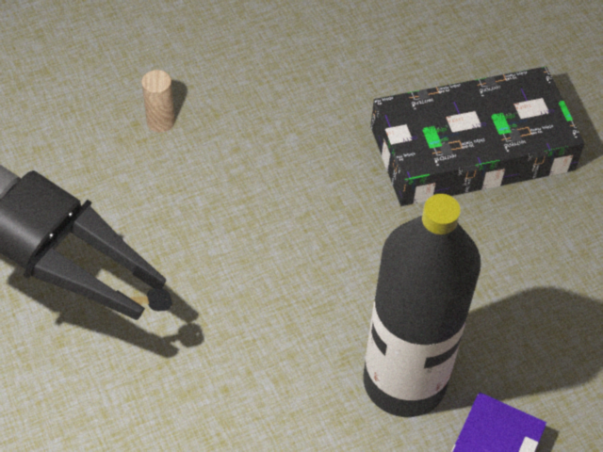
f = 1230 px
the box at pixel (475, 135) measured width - 13 cm
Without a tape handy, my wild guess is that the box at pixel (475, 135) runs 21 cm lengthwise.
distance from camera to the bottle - 107 cm
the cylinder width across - 3 cm
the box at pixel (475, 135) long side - 22 cm
